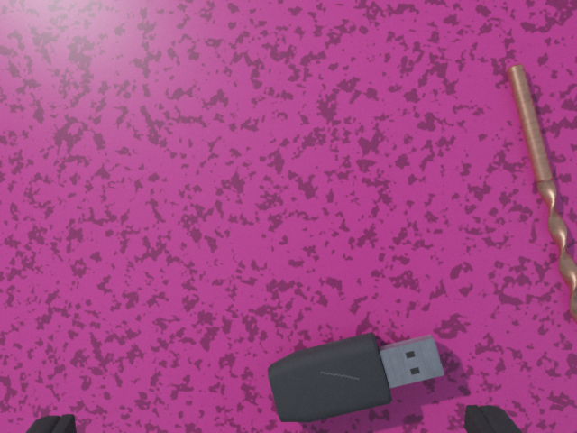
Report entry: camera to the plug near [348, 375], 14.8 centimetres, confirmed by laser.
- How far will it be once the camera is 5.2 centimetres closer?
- 9.6 centimetres.
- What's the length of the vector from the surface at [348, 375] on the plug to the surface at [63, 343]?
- 9.1 centimetres.
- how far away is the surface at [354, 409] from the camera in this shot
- 14.8 centimetres.
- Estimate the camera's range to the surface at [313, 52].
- 16.6 centimetres.
